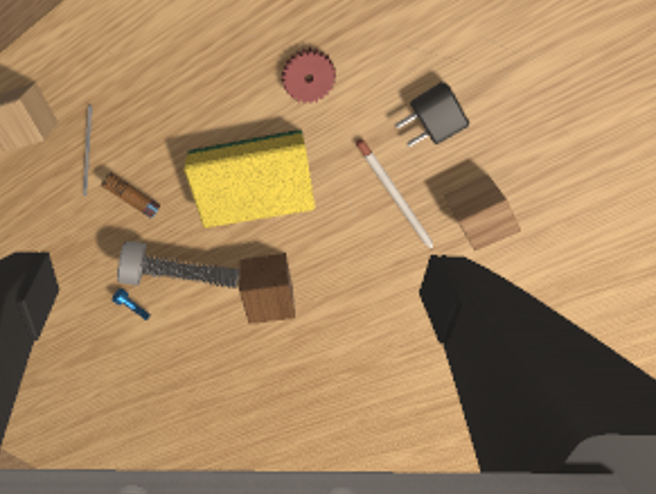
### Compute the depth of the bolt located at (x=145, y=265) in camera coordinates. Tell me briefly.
Around 41cm.

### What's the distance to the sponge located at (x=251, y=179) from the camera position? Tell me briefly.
Roughly 36.5cm from the viewpoint.

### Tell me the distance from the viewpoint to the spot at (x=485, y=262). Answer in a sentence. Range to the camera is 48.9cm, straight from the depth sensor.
The camera is 48.9cm from the spot at (x=485, y=262).

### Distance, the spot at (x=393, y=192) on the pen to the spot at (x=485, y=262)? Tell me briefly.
Straight line: 13cm.

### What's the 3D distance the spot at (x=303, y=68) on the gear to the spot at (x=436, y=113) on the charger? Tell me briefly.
10cm

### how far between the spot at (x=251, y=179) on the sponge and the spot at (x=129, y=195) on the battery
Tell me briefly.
10.4cm

